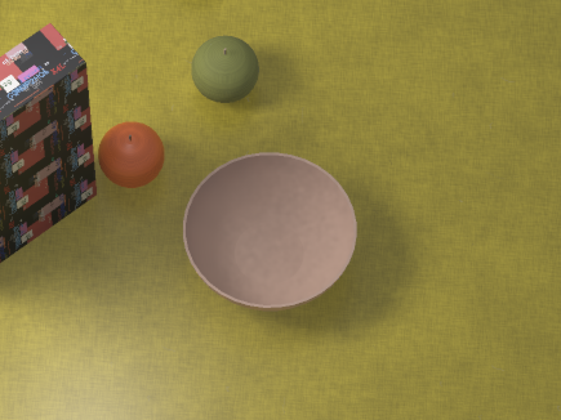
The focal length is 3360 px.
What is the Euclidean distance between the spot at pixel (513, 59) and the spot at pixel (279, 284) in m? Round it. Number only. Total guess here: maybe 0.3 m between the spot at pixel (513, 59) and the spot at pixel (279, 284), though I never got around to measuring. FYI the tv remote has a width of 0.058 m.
0.4
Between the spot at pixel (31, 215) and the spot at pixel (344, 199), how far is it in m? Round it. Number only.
0.3
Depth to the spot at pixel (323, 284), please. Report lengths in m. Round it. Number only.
3.6
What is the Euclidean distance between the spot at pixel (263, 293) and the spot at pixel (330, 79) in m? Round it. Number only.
0.3
